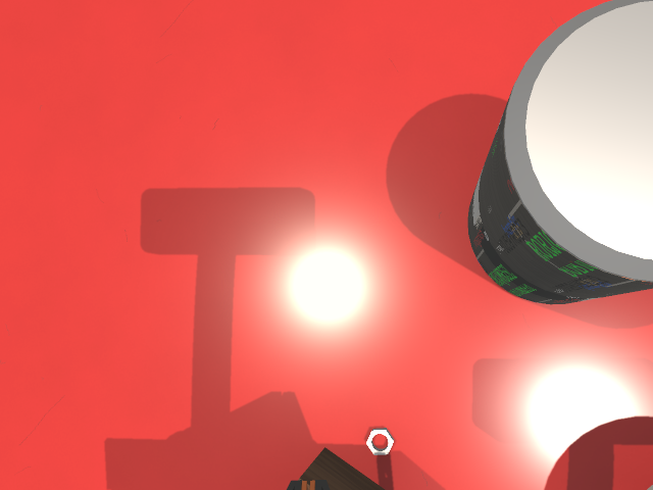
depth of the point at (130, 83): 28.6 centimetres.
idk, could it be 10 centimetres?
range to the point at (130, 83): 28.6 centimetres.
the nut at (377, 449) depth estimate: 24.1 centimetres.
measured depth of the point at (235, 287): 26.3 centimetres.
